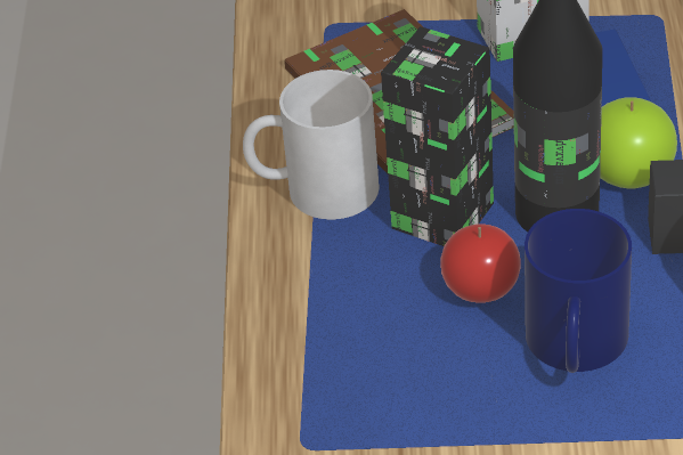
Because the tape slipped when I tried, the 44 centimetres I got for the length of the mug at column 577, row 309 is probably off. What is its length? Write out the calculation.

Depth ≈ 171.0 cm
Edges: (578, 209), (578, 371)
Size in the image = 371 - 209 = 162 px
Focal length ≈ 2080 px
Real size = depth * size in the image / focal length = 171.0 * 162 / 2080 = 13.3 cm
